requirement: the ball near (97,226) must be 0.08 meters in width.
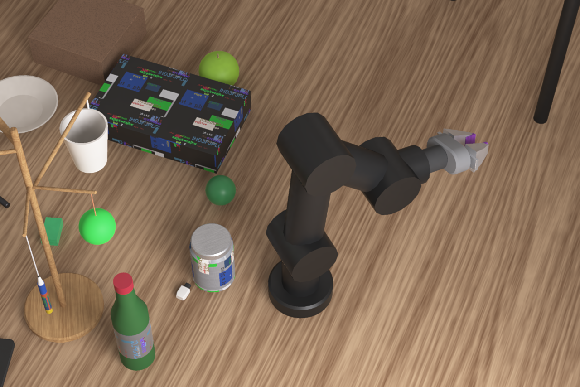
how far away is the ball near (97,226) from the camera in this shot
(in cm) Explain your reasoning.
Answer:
True size ≈ 5.6 cm
Edges: (80, 218), (113, 234)
Size in pixels = √((113 - 80)² + (234 - 218)²) = 37 px
Focal length ≈ 1140 px
Distance = focal length × true size / size in pixels = 1140 × 5.6 / 37 = 172.5 cm
